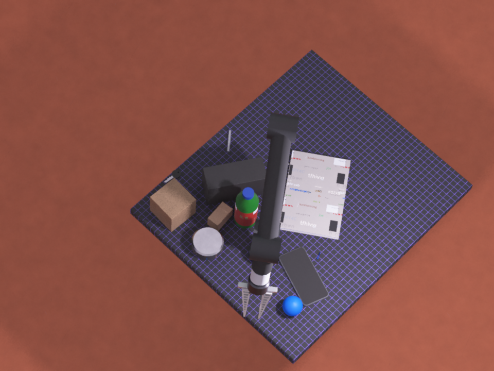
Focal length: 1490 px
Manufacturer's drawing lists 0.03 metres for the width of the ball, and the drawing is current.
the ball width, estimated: 0.03 metres
